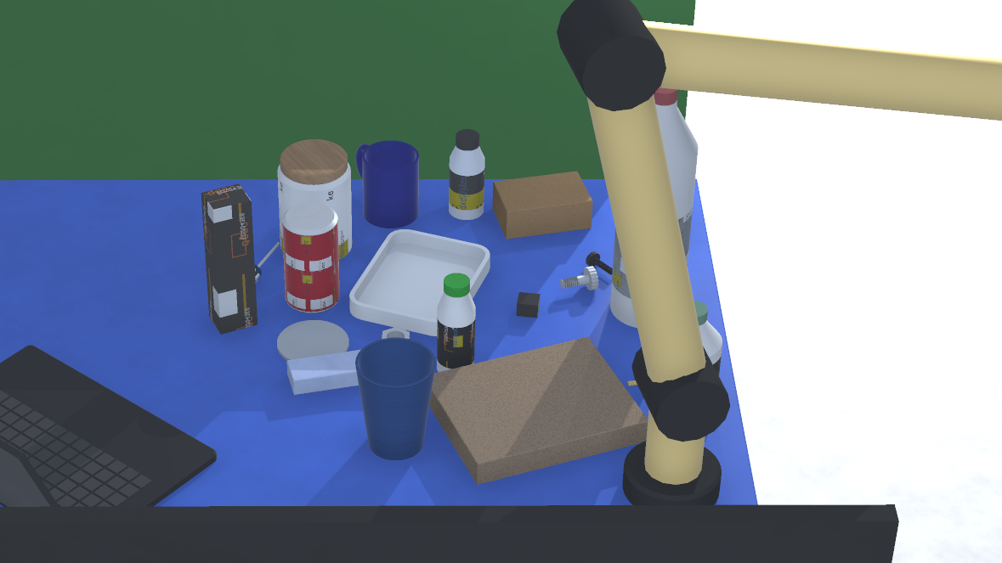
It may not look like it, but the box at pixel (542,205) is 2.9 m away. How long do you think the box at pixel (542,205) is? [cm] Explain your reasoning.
Distance ≈ 290.0 cm, as given
Endpoints: (494, 211), (591, 198)
Size in pixels = √((591 − 494)² + (211 − 198)²) = 98 px
Focal length ≈ 2280 px
Real size = distance × size in pixels ÷ focal length = 290.0 × 98 ÷ 2280 = 12.5 cm
